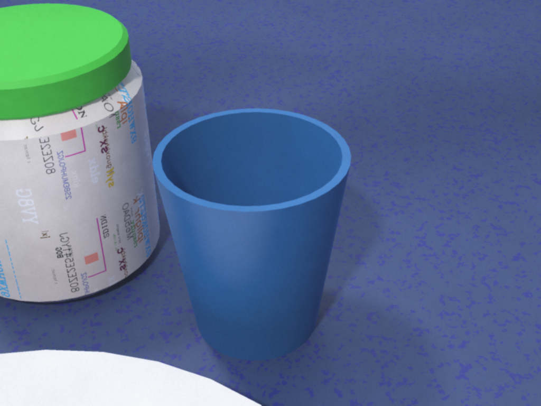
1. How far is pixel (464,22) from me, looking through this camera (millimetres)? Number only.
574
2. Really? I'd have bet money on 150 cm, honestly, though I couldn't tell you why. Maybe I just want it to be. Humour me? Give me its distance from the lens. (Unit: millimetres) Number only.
574
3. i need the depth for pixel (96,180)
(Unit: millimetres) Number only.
294
